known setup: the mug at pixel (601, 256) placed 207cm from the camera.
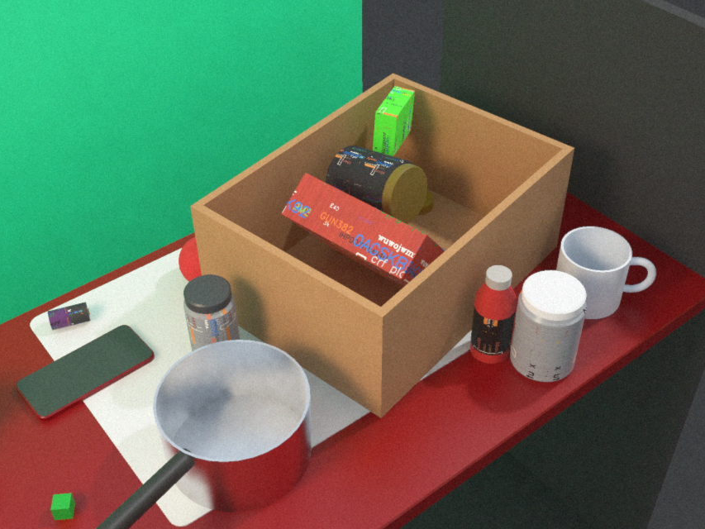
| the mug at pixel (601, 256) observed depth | 207cm |
